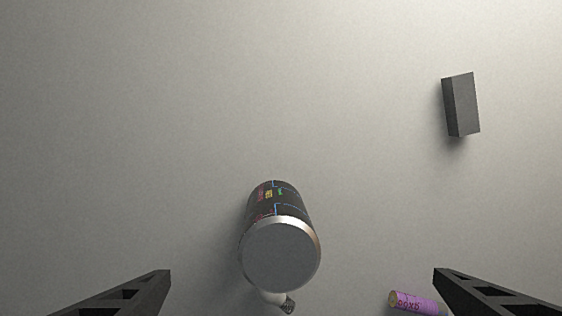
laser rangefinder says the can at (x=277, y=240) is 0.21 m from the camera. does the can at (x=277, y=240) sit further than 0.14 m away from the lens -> Yes
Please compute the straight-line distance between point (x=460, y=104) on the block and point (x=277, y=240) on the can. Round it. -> 0.24 m
